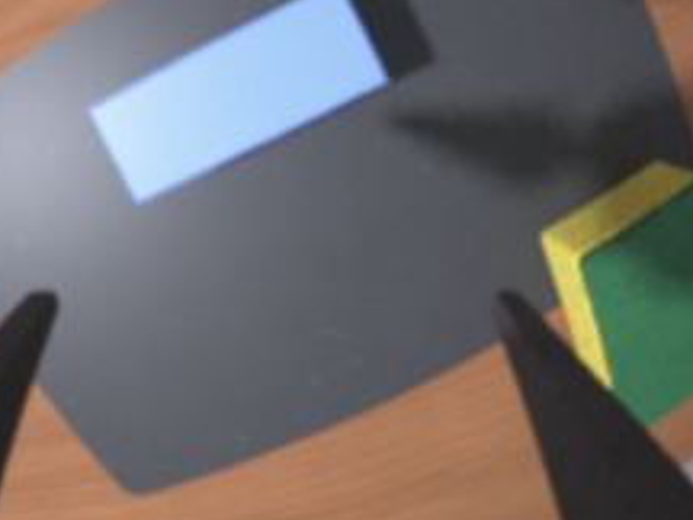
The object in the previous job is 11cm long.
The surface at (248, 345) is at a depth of 23.4cm.
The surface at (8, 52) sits 18.2cm from the camera.
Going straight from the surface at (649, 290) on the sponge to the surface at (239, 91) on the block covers 17.4cm.
